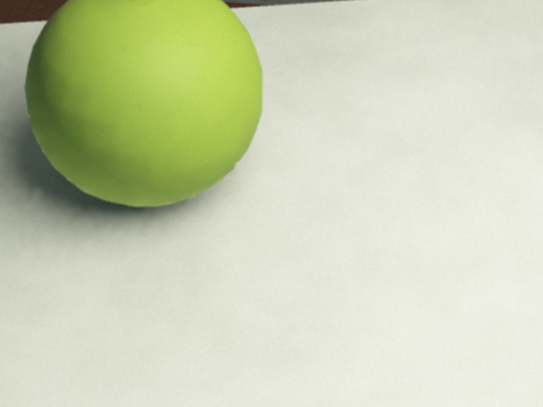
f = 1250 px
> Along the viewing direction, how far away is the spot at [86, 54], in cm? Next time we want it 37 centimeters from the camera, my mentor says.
about 37.2 centimeters
